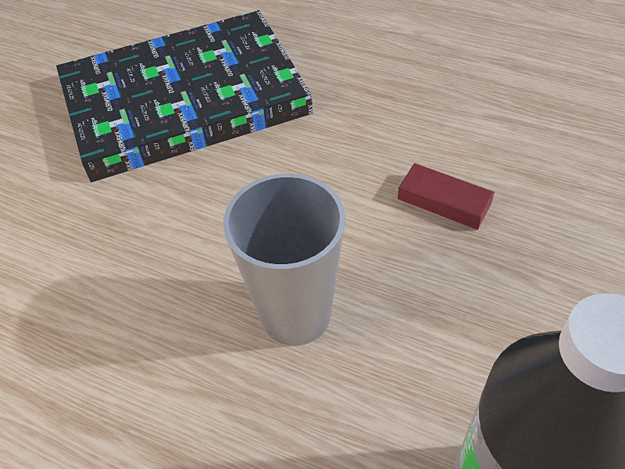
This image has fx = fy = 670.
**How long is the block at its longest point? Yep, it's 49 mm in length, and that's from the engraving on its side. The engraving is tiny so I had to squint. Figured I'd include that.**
49 mm

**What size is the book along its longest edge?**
143 mm

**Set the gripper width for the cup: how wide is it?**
47 mm

